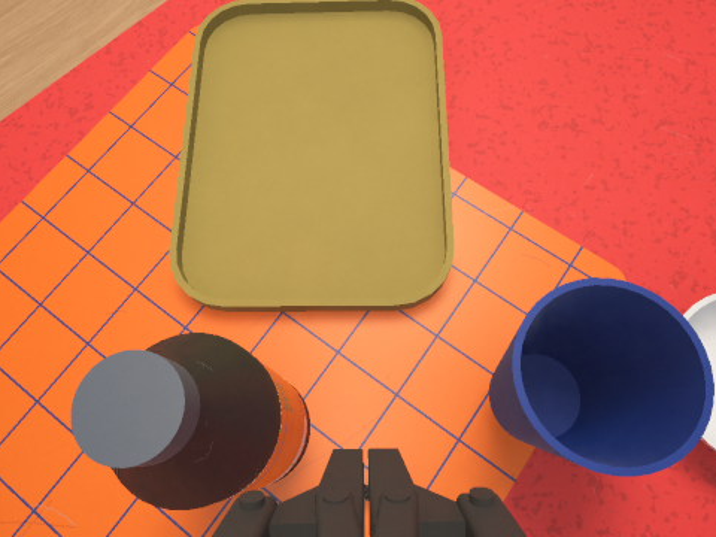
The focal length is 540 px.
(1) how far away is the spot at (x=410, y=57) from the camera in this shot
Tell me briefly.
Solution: 35.9 cm.
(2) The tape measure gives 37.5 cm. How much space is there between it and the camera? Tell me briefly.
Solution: 37.5 cm, going by the figure you gave.
